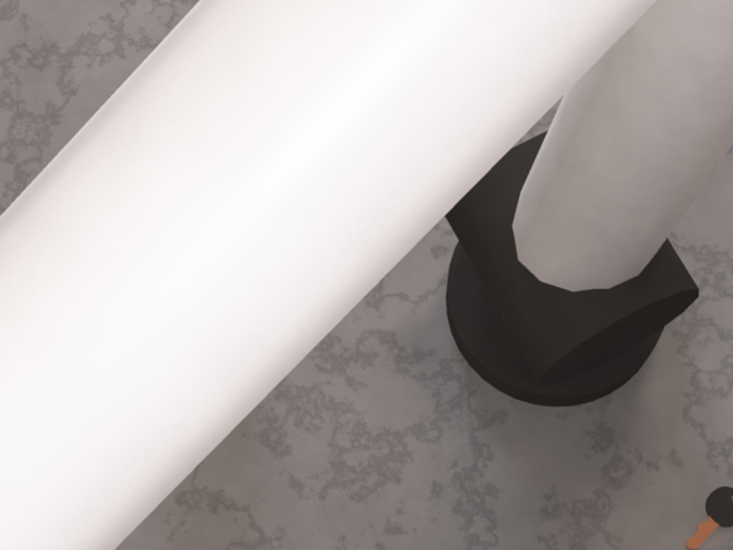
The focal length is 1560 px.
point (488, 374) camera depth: 37 in
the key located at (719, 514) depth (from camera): 36 in
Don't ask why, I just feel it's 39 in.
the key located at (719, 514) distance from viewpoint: 36 in
